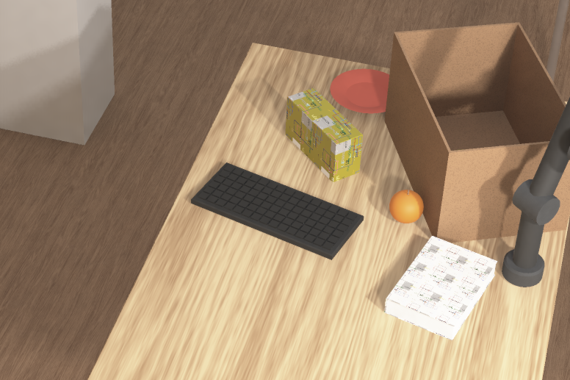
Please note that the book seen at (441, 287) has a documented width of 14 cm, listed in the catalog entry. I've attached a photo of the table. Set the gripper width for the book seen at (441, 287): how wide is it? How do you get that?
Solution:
Real span ≈ 14.0 cm (your figure)
There's nothing to calculate: the width is 14.0 cm.
